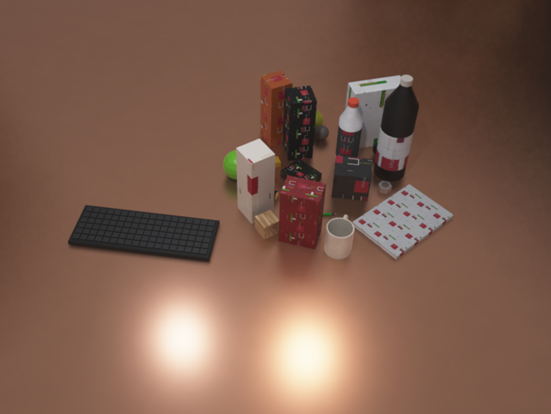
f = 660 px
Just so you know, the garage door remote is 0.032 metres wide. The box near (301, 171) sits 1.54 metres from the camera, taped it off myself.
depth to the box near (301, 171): 1.54 metres.
